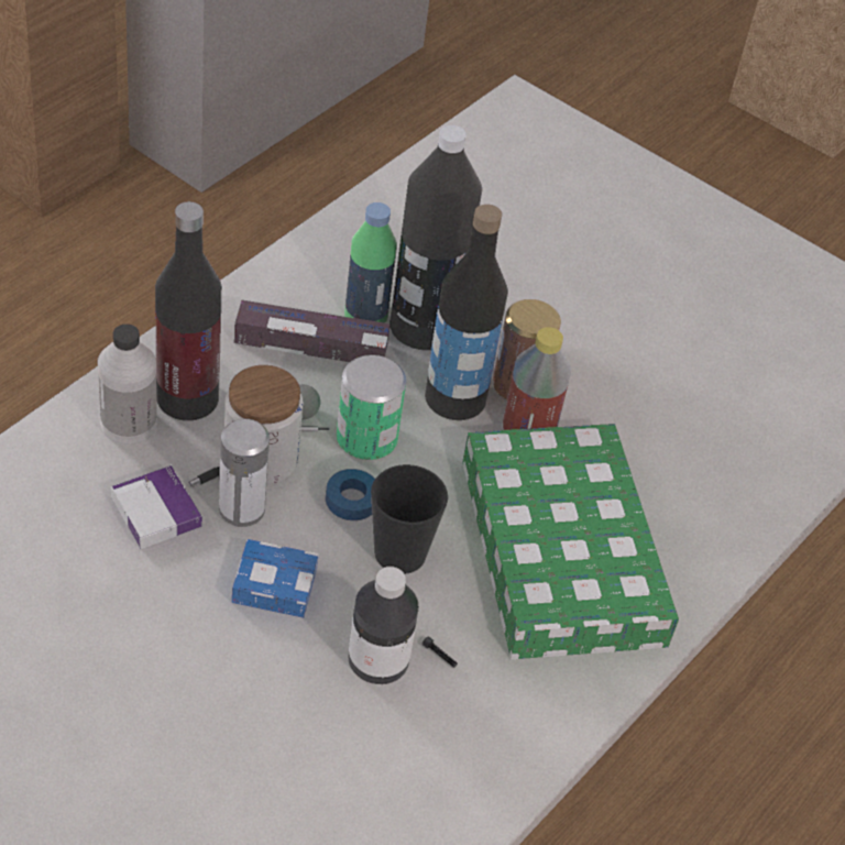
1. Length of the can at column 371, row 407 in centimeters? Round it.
13
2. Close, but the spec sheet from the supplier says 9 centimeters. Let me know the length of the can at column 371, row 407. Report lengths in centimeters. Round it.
9
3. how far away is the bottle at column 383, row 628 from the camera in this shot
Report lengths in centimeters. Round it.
128
